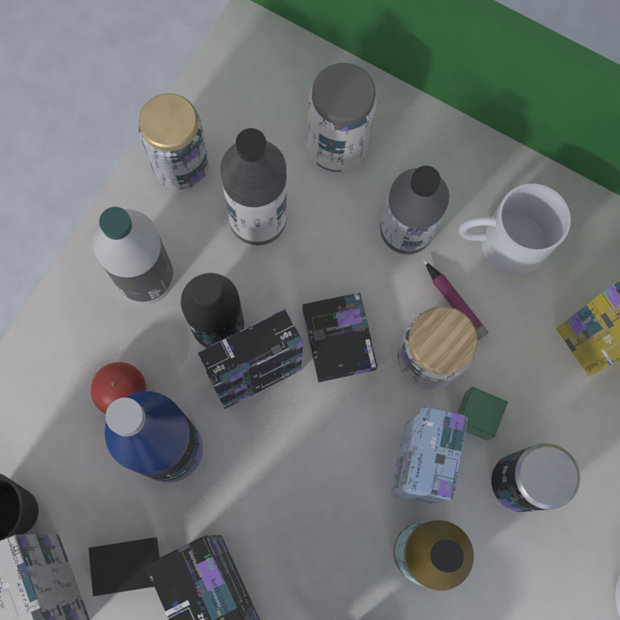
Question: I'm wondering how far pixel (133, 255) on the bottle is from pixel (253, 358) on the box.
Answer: approximately 164mm

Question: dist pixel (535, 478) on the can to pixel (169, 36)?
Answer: approximately 1573mm

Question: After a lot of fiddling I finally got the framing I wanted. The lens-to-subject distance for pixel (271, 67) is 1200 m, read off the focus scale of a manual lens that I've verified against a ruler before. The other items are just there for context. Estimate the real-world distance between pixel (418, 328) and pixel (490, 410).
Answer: approximately 130mm

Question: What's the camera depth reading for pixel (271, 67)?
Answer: It looks closer to 1162mm, so I'd double-check that 1200 m.

